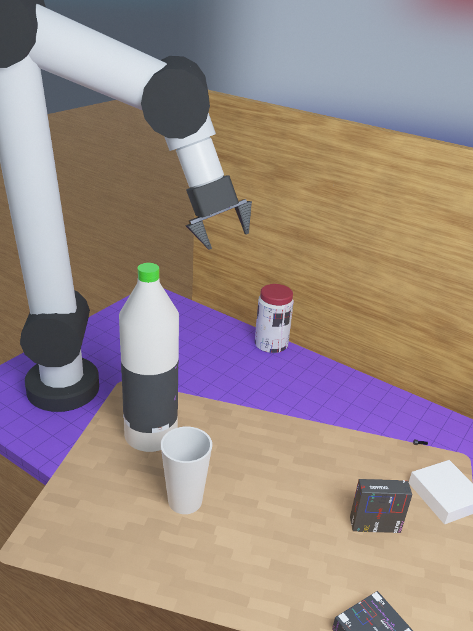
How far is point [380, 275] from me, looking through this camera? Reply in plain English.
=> About 130.4 centimetres from the camera.
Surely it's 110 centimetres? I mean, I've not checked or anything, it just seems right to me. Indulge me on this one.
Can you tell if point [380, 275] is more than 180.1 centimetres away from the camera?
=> no
